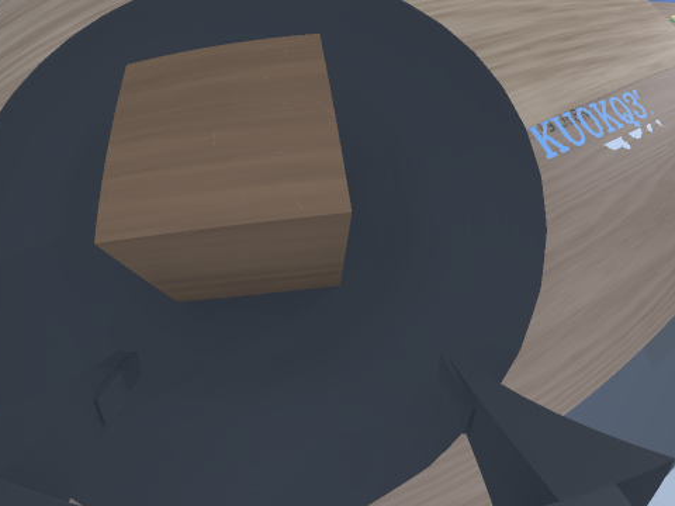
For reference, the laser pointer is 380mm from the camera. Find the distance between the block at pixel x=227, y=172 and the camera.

82mm.

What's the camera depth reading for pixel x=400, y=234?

139mm.

